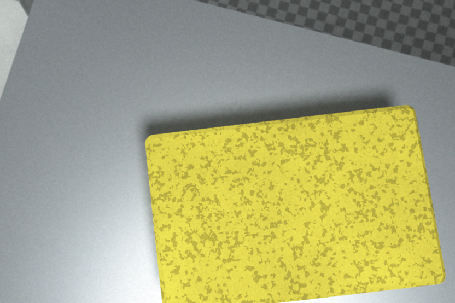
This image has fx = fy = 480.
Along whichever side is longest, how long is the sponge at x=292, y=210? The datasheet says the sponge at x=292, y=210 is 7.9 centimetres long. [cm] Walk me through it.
True size ≈ 7.9 cm (as stated)
No estimate is needed, so the answer is 7.9 cm.
